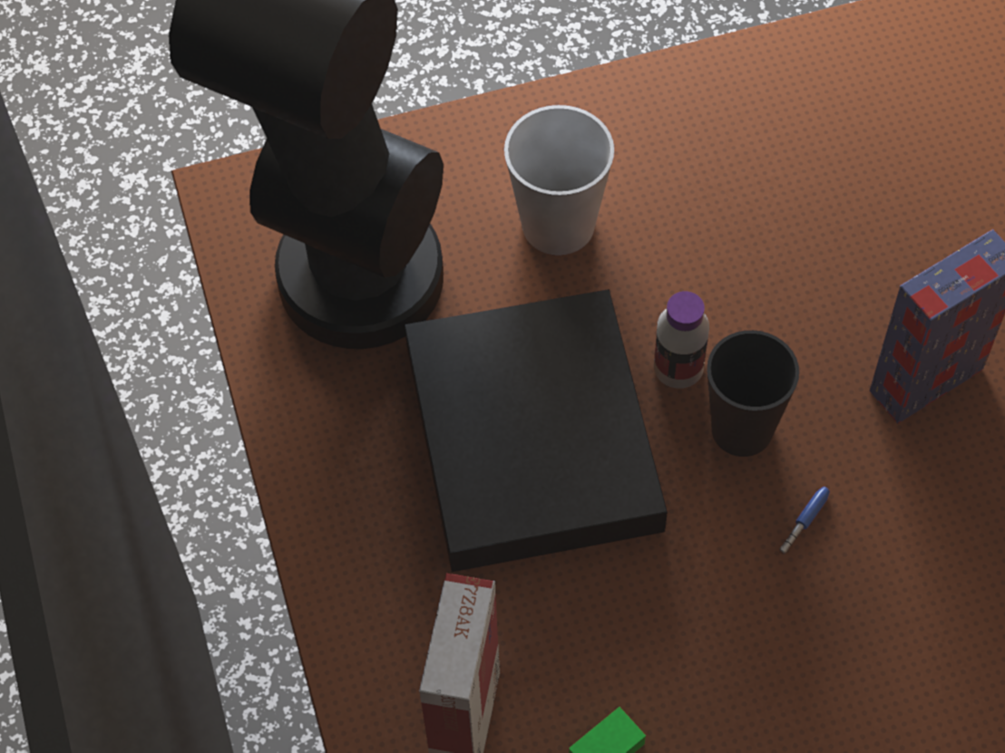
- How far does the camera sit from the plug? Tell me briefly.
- About 1.6 m.
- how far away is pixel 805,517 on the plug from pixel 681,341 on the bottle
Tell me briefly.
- Approximately 0.17 m.
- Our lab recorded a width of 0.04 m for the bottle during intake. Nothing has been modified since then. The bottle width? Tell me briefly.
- Based on your figure, 0.04 m.
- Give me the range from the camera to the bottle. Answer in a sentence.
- The camera is 1.54 m from the bottle.
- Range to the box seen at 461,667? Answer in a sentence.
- It's 1.3 m away.
